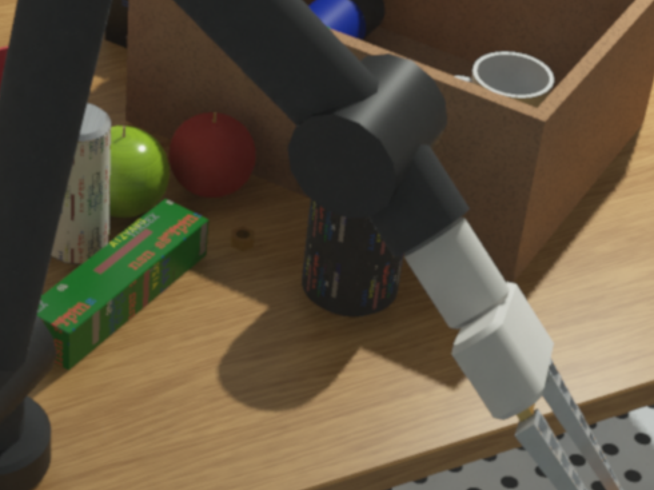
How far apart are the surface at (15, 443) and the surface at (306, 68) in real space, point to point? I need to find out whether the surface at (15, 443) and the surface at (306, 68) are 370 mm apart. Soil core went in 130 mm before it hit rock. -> 427 mm
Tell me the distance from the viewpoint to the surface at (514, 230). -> 1568 mm
